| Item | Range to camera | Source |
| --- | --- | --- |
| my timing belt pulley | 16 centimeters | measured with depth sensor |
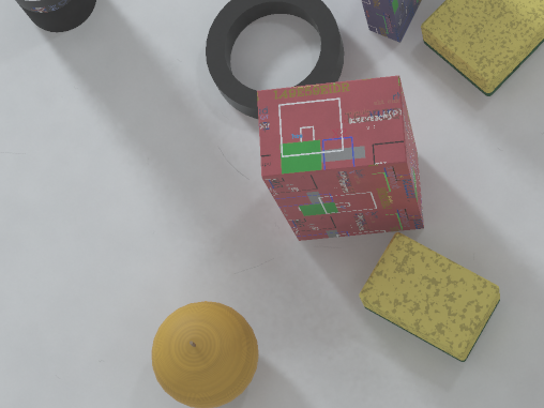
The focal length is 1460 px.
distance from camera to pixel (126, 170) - 114.8 centimeters
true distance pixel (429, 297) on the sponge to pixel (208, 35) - 27.6 centimeters
